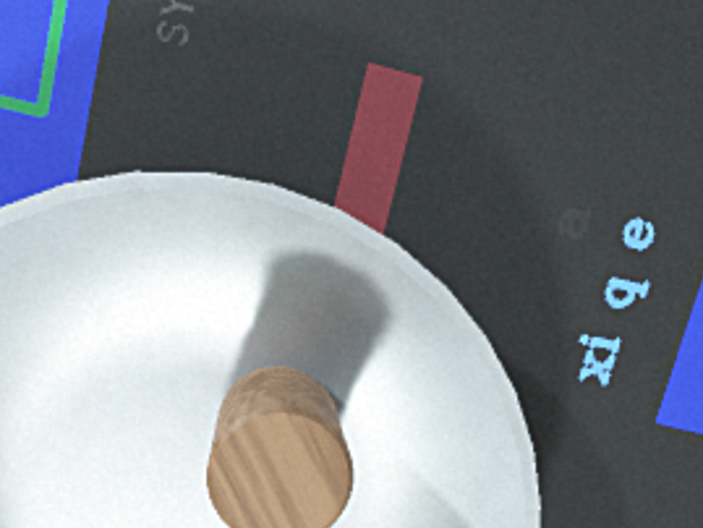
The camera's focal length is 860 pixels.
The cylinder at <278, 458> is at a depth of 5.9 inches.
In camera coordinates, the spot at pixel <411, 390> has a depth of 7.2 inches.
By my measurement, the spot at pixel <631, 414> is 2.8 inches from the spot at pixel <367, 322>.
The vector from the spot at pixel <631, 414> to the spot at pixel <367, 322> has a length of 2.8 inches.
